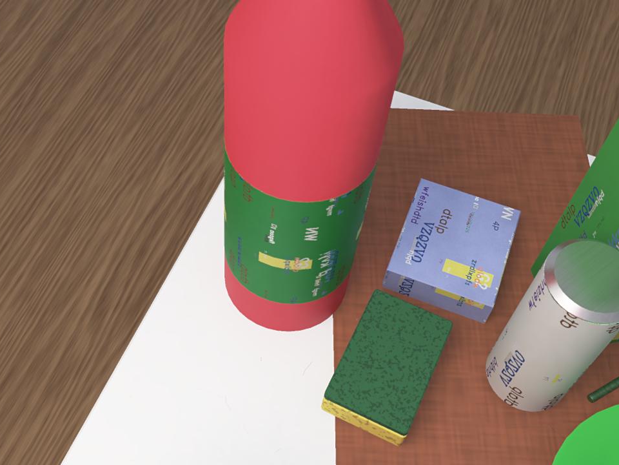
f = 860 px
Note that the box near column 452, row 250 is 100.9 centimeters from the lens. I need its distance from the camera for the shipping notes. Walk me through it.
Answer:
Distance = 100.9 cm (given)
There's nothing to calculate: the depth is 100.9 cm.
